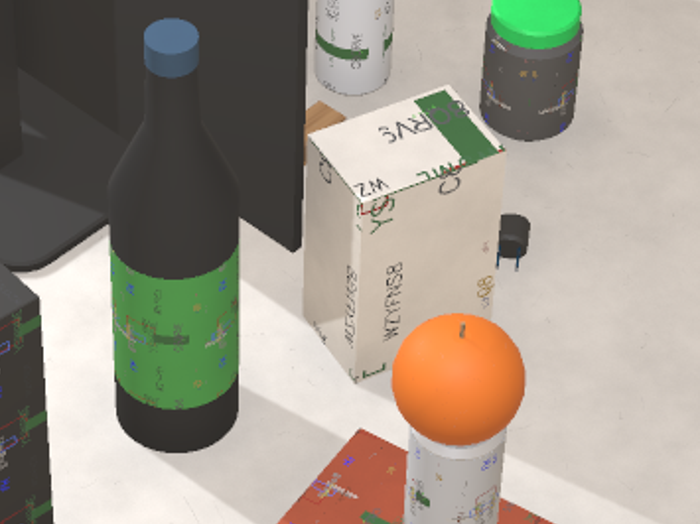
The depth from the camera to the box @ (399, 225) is 1.77 m.
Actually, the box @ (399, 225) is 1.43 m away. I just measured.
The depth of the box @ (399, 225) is 1.43 m.
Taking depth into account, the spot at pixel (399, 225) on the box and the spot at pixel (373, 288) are 0.04 m apart.
